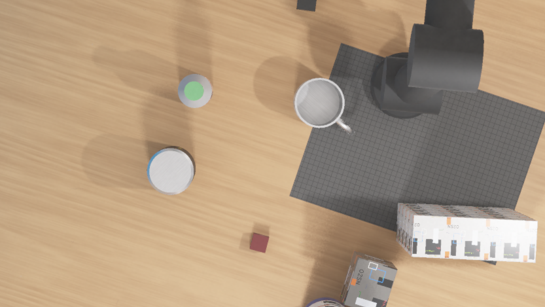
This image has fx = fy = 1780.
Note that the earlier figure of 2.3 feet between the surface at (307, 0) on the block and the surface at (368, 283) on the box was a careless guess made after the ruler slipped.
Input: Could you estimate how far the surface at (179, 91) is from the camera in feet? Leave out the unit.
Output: 9.2
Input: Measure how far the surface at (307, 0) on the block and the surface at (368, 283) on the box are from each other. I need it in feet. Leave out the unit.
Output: 1.5
